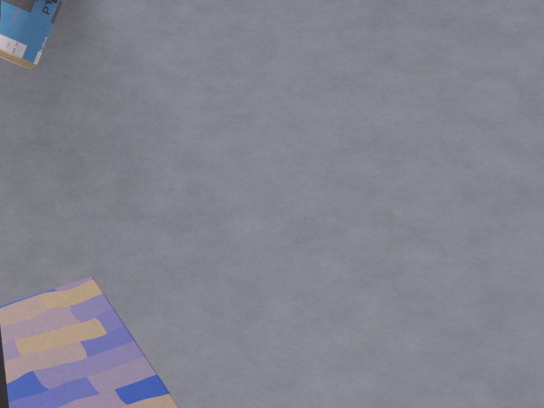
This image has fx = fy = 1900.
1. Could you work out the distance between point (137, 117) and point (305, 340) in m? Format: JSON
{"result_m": 0.62}
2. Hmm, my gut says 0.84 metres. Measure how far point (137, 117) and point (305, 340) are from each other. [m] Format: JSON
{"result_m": 0.62}
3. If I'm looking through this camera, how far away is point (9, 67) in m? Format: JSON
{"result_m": 3.34}
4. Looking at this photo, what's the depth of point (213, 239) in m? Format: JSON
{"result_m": 2.98}
